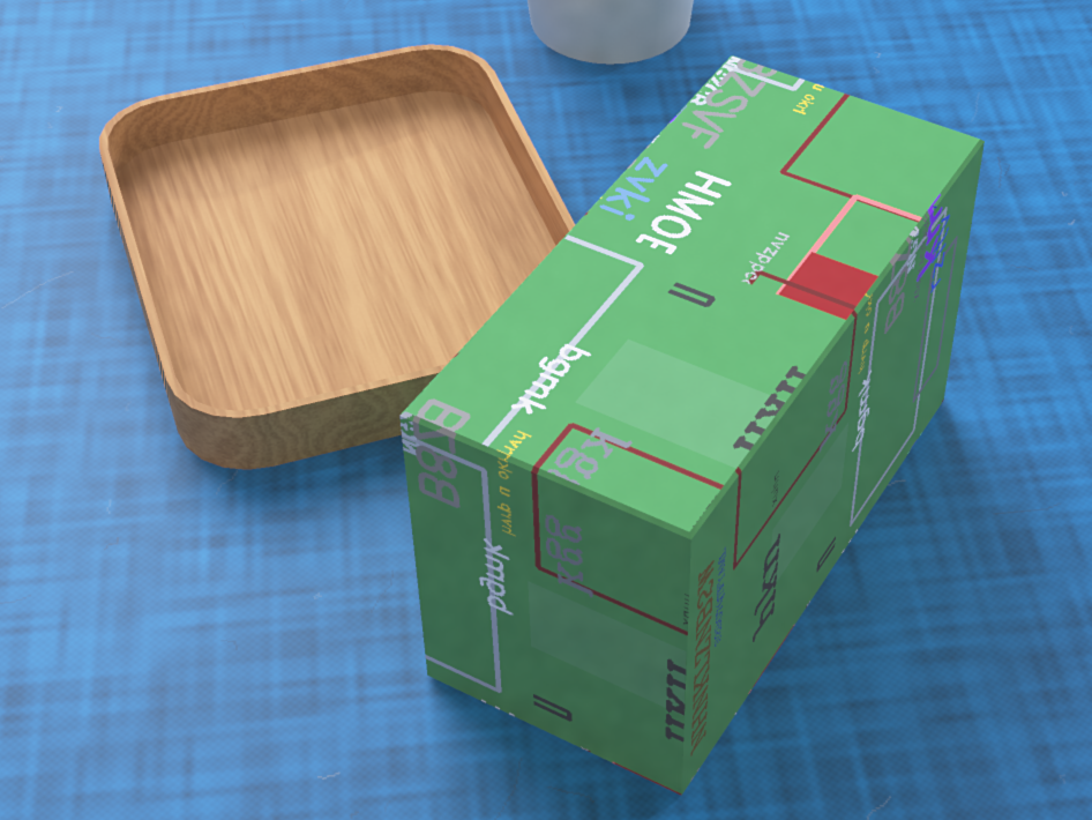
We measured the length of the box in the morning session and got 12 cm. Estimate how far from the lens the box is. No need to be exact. 30 cm
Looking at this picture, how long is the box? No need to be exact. 12 cm
